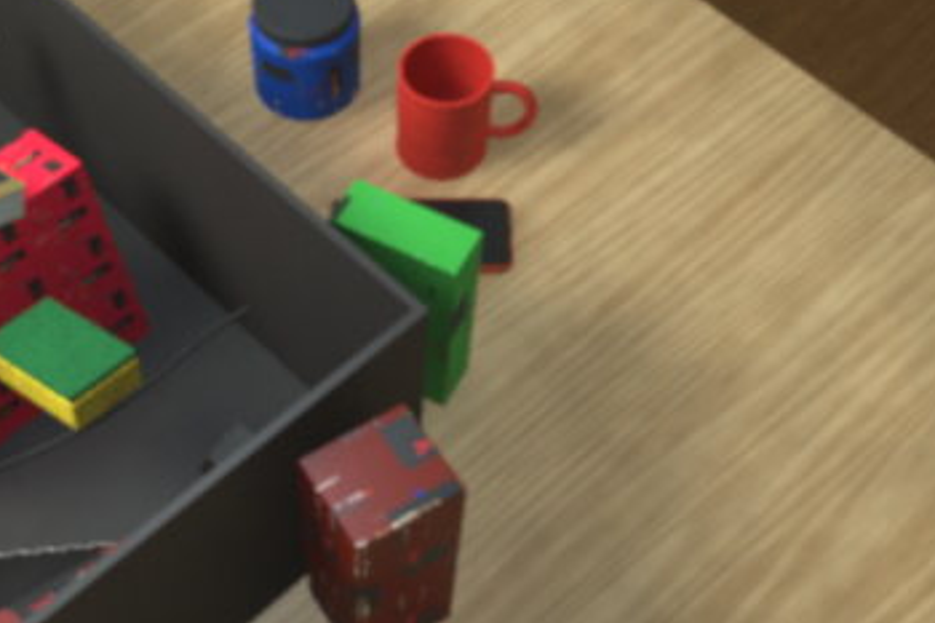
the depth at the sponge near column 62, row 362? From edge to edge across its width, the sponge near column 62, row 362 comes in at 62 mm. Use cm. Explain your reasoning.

Actual size ≈ 6.2 cm, as given
Edge pixels: (36, 402), (89, 322)
Size in the image = sqrt((89 - 36)^2 + (402 - 322)^2) = 96 px
Focal length ≈ 1460 px
Depth = focal length * actual size / size in the image = 1460 * 6.2 / 96 = 94.3 cm
